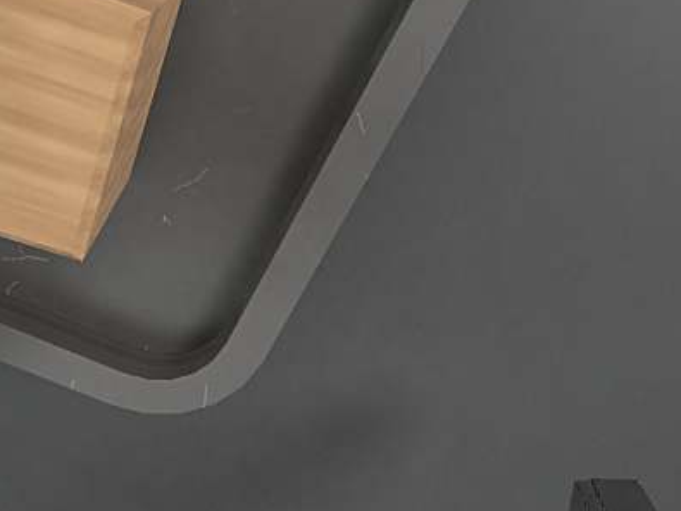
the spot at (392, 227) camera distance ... 13.4 centimeters
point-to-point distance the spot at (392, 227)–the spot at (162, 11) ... 5.5 centimeters
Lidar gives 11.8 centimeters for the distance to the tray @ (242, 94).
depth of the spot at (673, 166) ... 13.2 centimeters
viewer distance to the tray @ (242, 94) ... 11.8 centimeters
